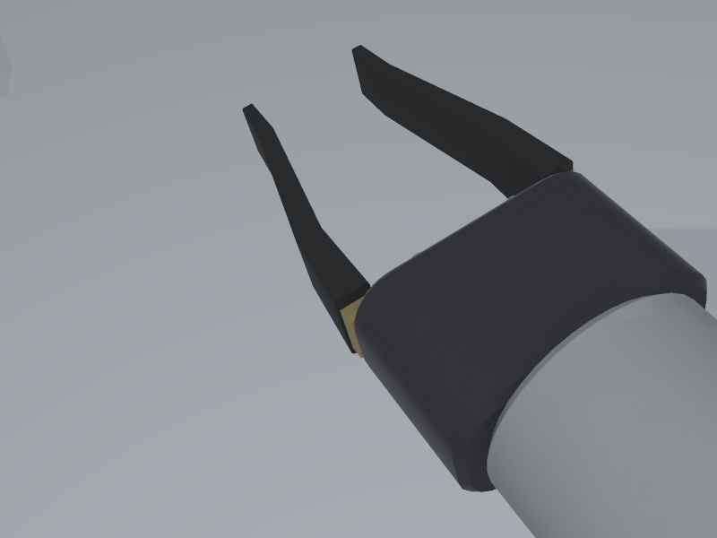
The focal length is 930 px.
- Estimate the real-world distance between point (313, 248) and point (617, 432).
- About 11.6 cm apart.
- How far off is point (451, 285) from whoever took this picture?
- It's roughly 25.6 cm from the lens.
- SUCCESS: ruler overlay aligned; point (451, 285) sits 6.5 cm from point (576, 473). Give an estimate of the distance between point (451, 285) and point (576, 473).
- The stated value is 6.5 cm.
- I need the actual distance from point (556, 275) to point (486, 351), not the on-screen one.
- I get 3 cm.
